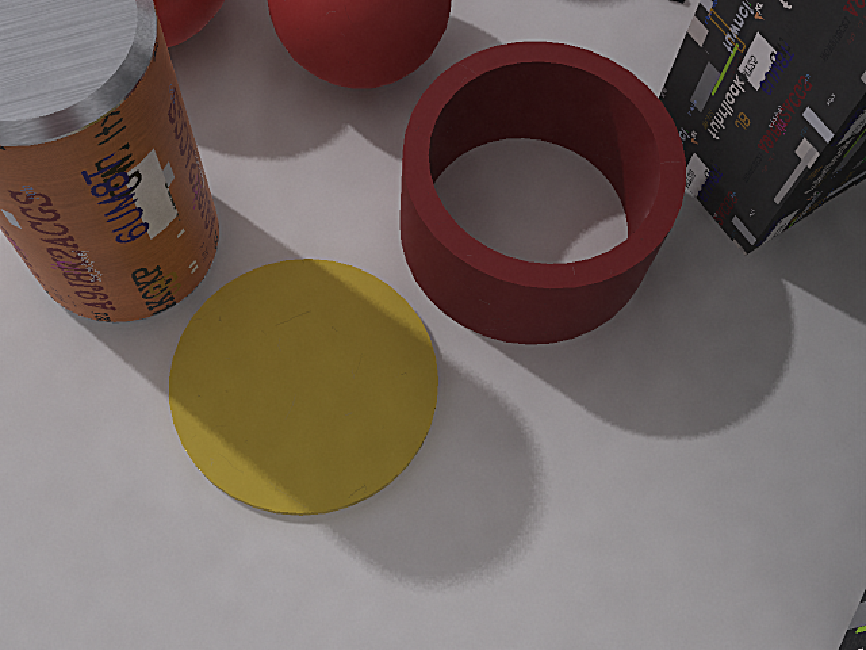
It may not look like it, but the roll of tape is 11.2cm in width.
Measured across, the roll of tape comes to 11.2cm.
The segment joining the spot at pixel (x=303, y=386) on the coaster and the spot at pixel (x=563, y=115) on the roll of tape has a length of 16.8cm.
